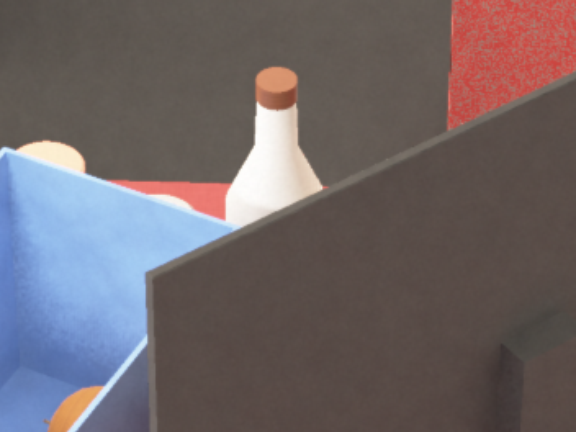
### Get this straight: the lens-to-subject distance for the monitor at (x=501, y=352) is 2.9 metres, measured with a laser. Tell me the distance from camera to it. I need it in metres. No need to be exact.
2.9 metres

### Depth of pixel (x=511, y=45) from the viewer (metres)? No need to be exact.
5.3 metres

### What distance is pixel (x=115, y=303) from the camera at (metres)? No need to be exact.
3.3 metres

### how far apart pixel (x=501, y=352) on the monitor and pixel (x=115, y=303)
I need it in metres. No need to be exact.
0.5 metres

